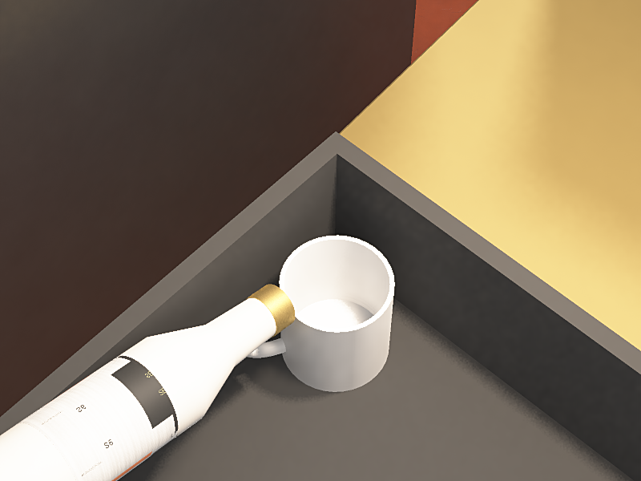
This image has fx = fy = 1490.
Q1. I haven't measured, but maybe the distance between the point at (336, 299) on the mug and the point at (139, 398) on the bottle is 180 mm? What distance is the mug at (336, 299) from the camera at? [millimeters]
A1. 1060

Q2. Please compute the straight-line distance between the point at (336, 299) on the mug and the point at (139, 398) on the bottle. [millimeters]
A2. 232

